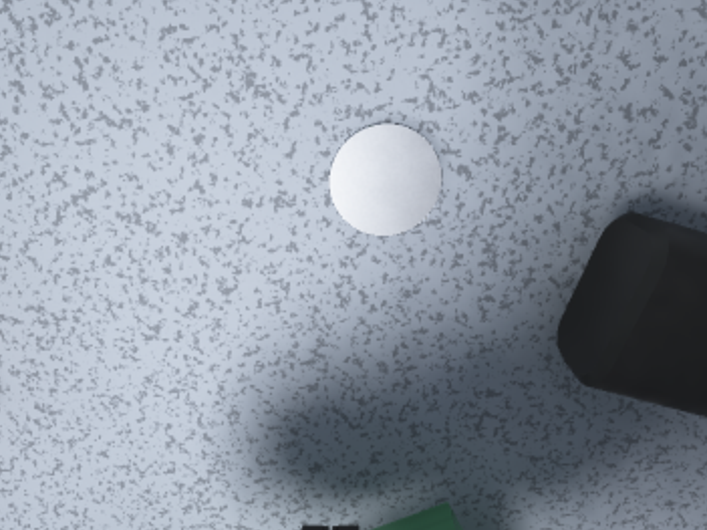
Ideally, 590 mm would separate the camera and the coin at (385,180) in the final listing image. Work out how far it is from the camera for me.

131 mm

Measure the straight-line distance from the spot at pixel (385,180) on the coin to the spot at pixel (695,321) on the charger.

67 mm

